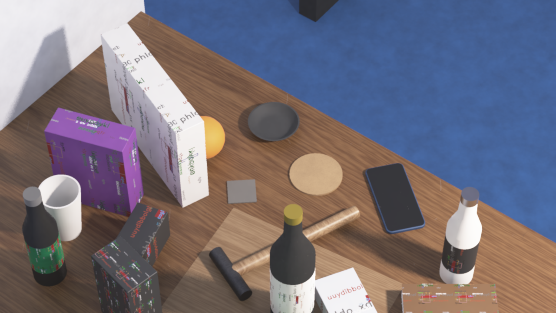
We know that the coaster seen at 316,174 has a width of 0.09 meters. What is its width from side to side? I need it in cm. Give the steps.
Physical span ~ 9.0 cm (given)
Answer: 9.0 cm
